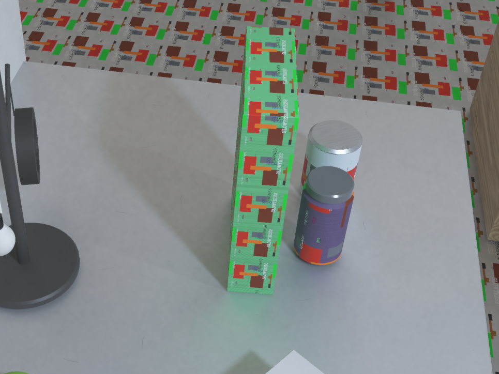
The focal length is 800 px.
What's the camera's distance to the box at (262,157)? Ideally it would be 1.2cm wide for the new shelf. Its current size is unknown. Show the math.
True size ≈ 6.4 cm
Opposite edges: (234, 157), (292, 162)
Apparent size = √((292 - 234)² + (162 - 157)²) = 58 px
Distance = focal length · true size / apparent size = 800 · 6.4 / 58 = 88.3 cm
